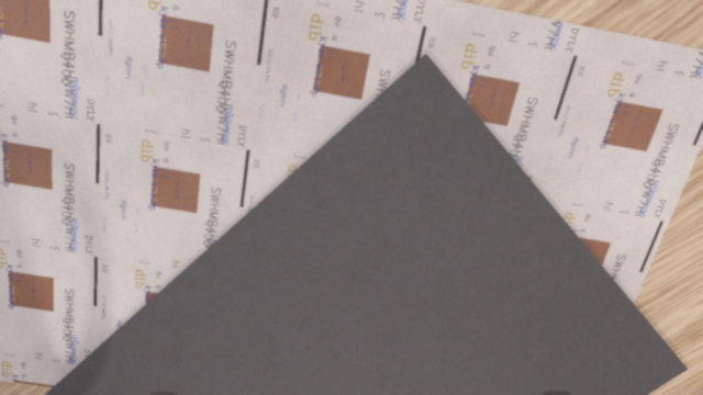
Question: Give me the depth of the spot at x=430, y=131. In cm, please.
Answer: 21.8 cm, roughly.

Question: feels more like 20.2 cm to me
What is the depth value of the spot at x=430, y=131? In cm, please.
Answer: Depth: 21.8 cm.

